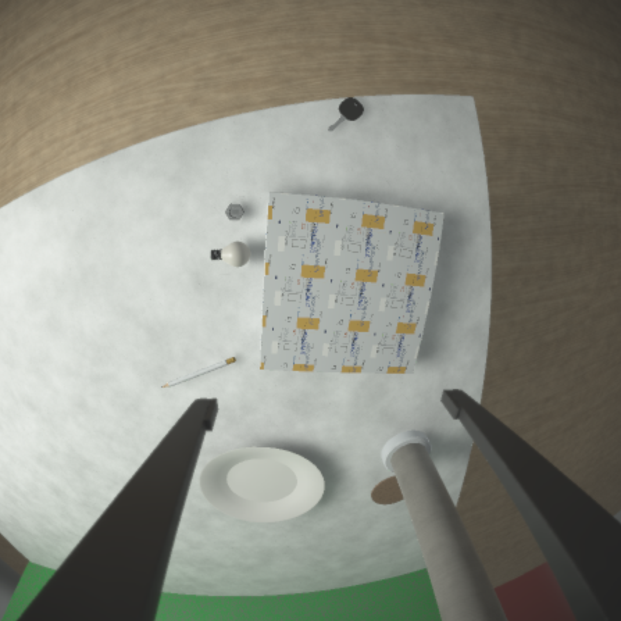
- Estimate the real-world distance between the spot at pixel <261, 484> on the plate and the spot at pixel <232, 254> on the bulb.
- 16.2 in
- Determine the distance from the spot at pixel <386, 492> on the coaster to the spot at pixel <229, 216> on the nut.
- 22.5 in
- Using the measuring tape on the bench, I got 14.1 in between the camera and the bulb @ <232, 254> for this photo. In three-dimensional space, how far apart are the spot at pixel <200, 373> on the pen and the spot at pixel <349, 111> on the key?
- 15.6 in
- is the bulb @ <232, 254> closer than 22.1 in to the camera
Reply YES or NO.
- YES
